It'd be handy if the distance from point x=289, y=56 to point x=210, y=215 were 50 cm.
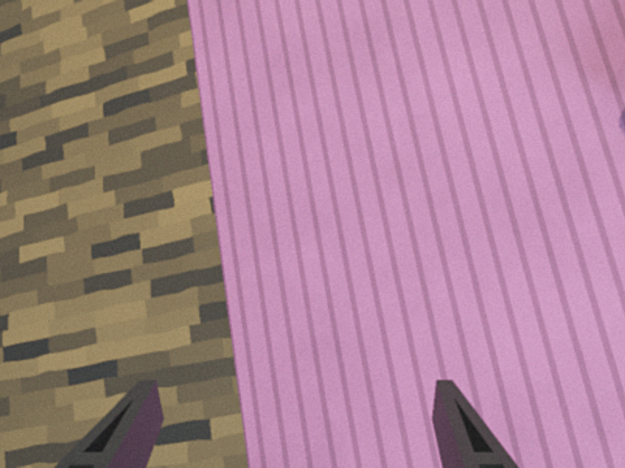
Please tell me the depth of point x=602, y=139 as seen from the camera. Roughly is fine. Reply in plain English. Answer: 20 cm, roughly.
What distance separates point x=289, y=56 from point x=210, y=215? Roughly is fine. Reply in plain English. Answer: About 104 cm.
